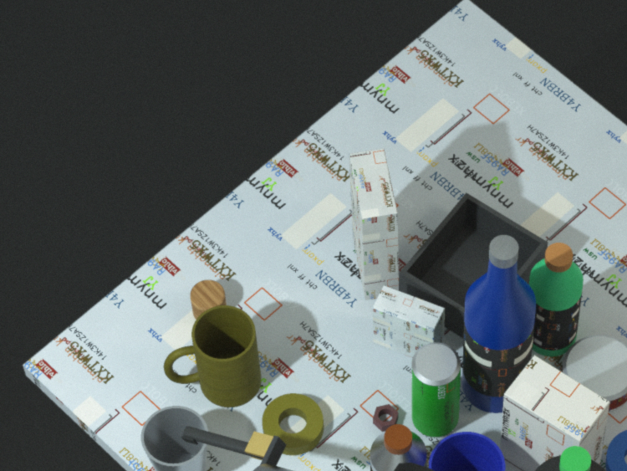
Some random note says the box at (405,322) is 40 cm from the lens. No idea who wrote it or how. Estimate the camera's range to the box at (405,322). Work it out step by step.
True size: about 8.5 cm
Endpoints: (373, 312), (443, 338)
Size in pixels = sqrt((443 - 373)^2 + (338 - 312)^2) = 75 px
Focal length: about 2370 px
Distance = focal length * true size / size in pixels = 2370 * 8.5 / 75 = 268.6 cm
